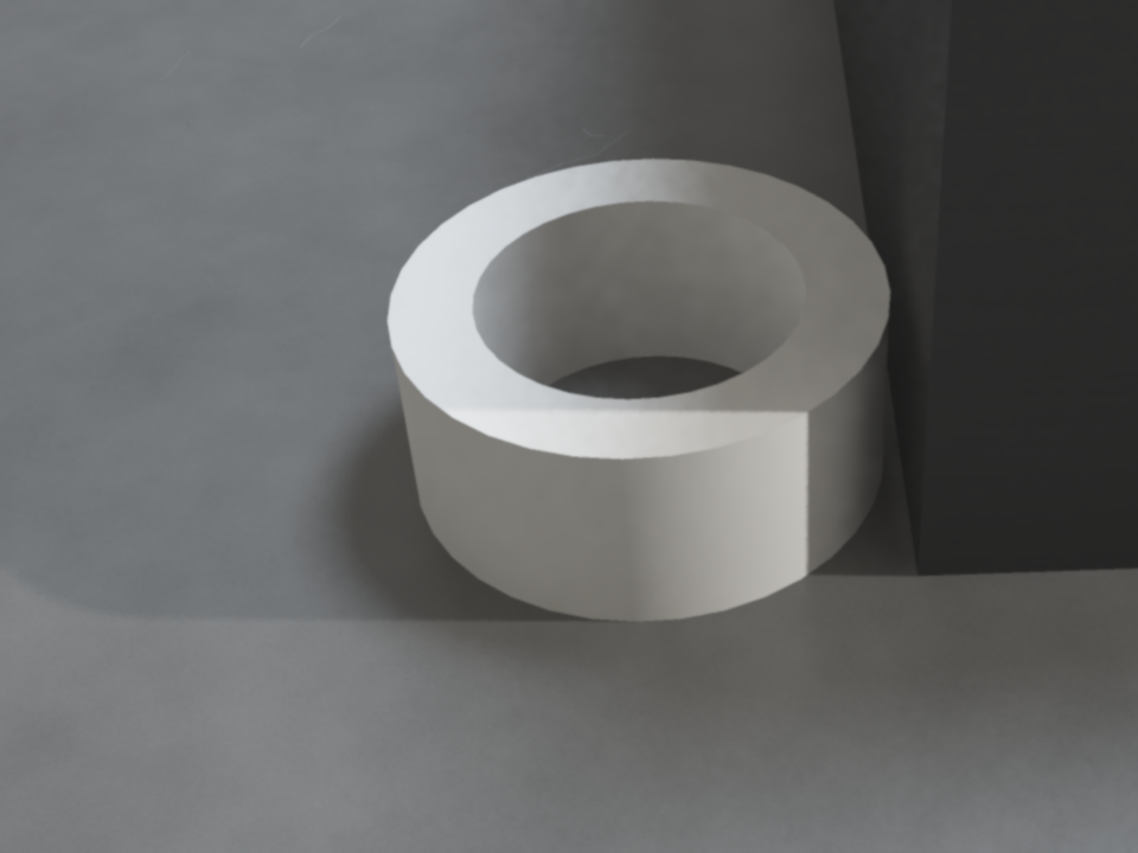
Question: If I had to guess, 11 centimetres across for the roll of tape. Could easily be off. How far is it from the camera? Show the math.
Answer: Real size: about 10.7 cm
Edges: (408, 431), (886, 347)
Size in the image = sqrt((886 - 408)^2 + (431 - 347)^2) = 485 px
Focal length: about 1850 px
Depth = focal length * real size / size in the image = 1850 * 10.7 / 485 = 40.8 cm
